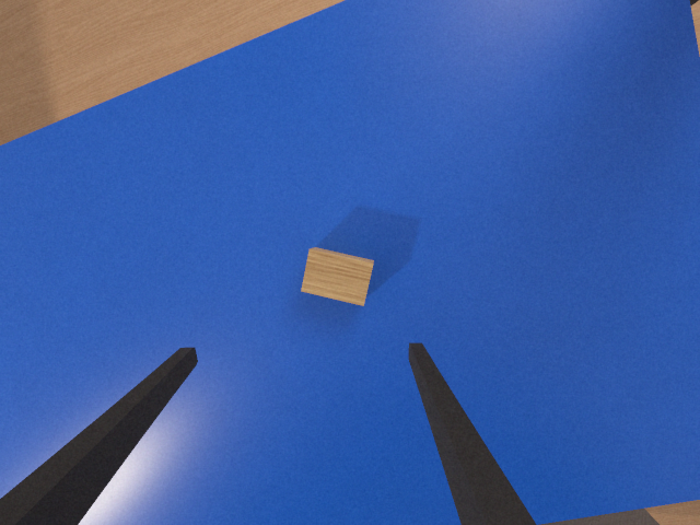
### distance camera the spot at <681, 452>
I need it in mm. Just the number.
238

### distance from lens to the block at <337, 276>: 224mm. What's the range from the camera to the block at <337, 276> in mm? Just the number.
224

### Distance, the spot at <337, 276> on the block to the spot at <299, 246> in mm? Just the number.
50

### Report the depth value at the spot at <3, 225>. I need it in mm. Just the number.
274

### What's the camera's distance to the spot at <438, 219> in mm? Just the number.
233

